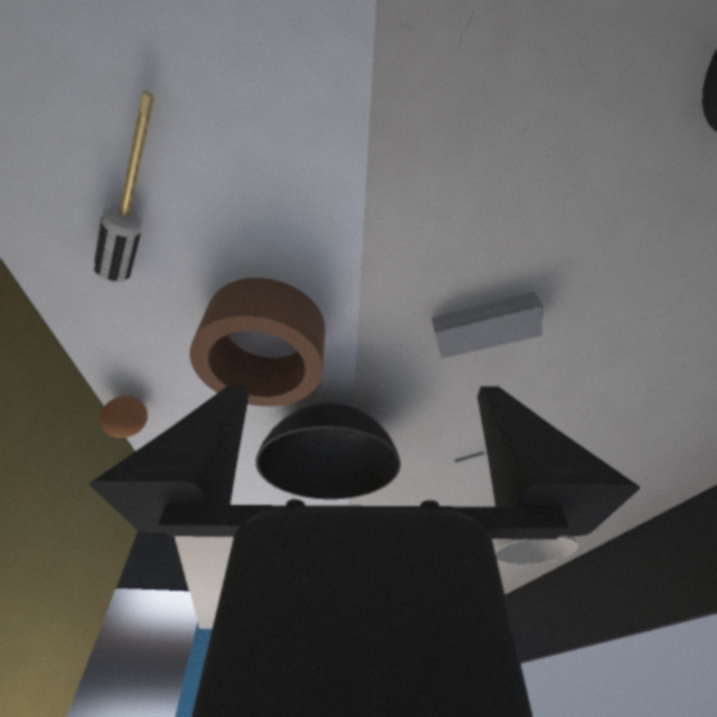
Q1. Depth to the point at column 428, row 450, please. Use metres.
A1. 0.487

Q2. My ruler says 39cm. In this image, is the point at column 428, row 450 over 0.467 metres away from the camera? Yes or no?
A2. no

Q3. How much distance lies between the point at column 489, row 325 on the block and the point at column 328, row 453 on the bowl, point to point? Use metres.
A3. 0.204

